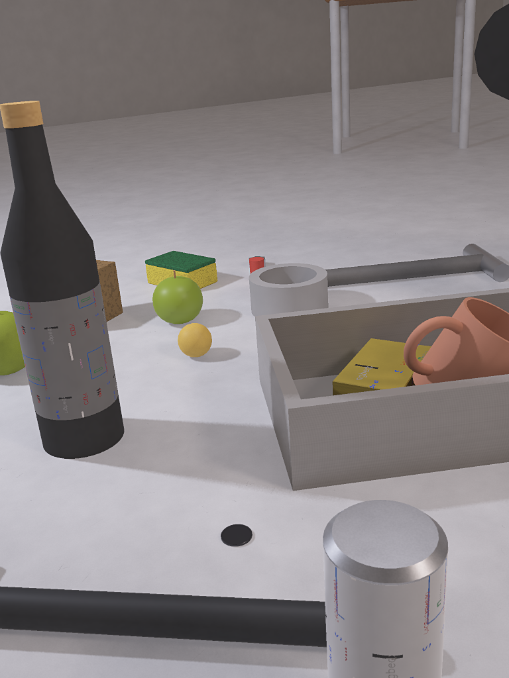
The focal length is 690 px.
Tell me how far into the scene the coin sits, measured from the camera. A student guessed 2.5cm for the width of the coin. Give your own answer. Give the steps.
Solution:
Physical size ≈ 2.3 cm
Endpoints: (221, 535), (252, 535)
Apparent size = 252 − 221 = 31 px
Depth = focal length × physical size / apparent size = 690 × 2.3 / 31 = 51.2 cm
